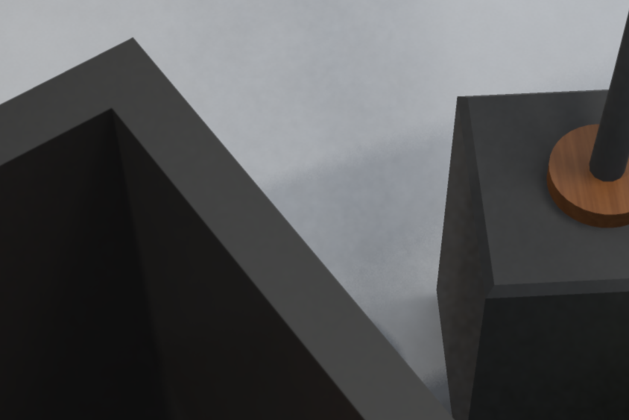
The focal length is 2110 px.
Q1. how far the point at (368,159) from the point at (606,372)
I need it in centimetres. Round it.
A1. About 12 cm.

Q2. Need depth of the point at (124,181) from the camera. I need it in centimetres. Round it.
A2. About 38 cm.

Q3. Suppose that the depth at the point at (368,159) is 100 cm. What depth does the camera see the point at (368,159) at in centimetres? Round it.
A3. 100 cm.

